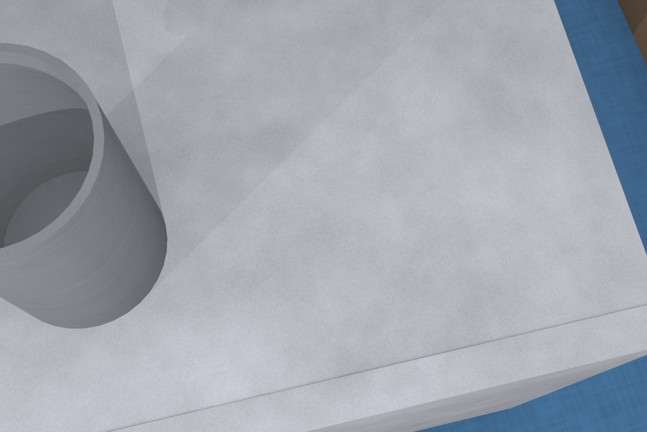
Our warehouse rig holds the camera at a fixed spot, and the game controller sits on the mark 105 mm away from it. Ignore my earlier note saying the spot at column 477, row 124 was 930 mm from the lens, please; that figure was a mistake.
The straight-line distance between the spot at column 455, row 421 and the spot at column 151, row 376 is 344 mm.
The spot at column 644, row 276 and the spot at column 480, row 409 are 201 mm apart.
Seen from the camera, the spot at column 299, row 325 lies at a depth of 335 mm.
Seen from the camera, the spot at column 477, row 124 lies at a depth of 363 mm.
